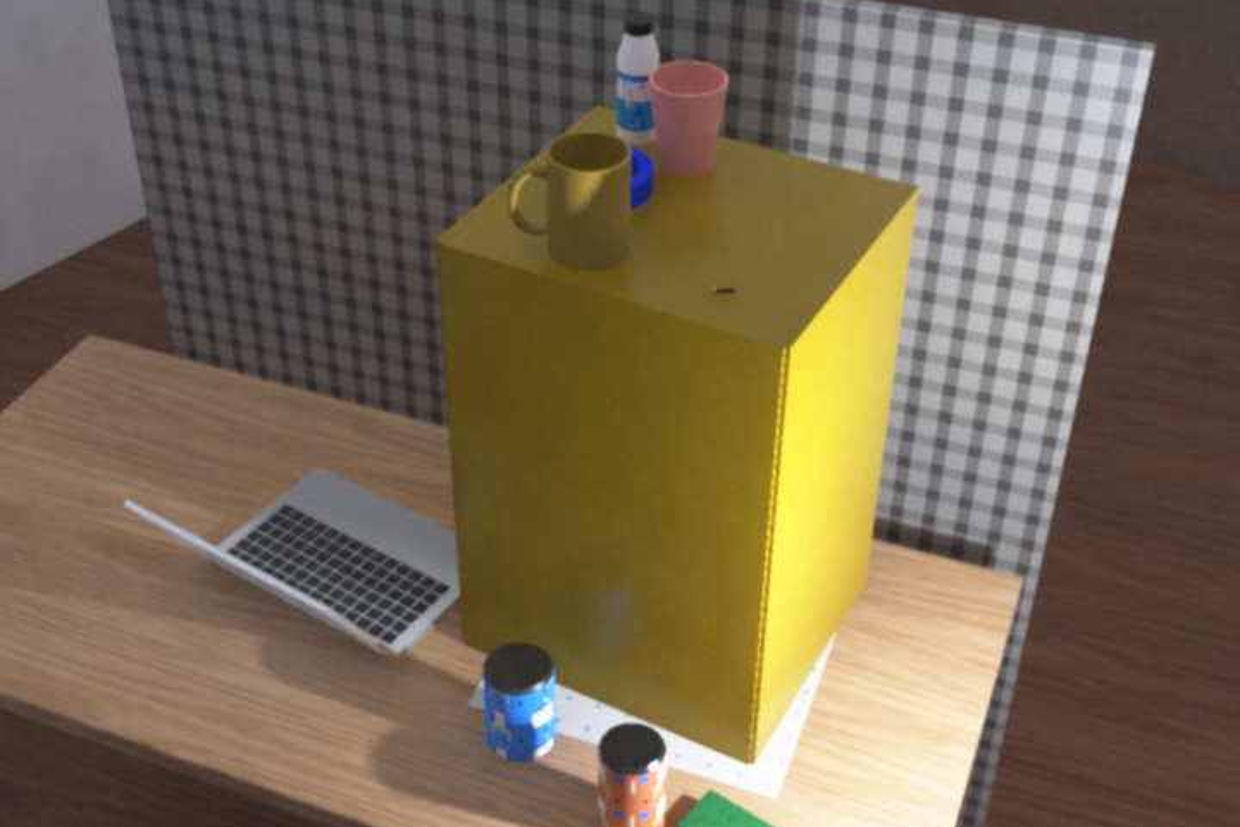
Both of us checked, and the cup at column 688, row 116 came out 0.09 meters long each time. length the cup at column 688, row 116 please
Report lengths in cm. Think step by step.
Real span = 9.0 cm, as given
So the length is 9.0 cm.
